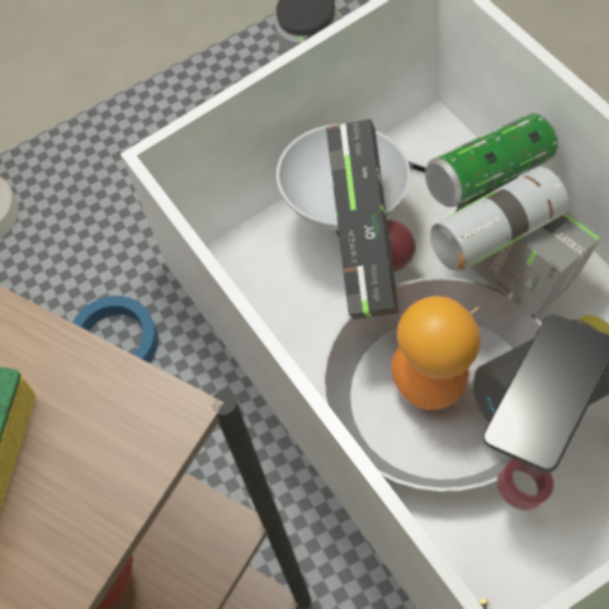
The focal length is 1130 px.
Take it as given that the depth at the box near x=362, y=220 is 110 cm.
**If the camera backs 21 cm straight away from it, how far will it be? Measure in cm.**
131

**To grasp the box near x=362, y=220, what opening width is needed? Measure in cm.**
4.6

